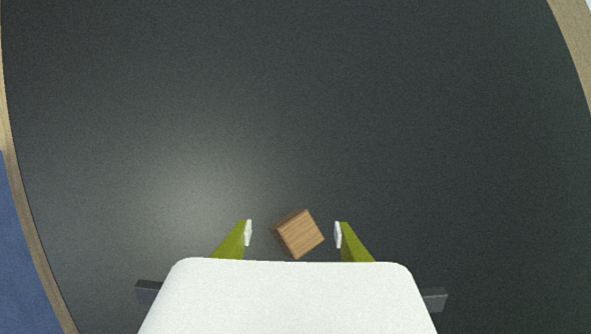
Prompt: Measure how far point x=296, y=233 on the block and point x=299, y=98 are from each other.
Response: 12 centimetres.

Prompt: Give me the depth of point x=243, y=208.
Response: 26.3 centimetres.

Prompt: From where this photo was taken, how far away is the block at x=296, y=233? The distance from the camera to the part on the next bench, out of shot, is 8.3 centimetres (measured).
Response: 24.6 centimetres.

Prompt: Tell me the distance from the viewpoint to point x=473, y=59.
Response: 39.5 centimetres.

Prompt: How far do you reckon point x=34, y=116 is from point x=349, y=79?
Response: 28.4 centimetres.

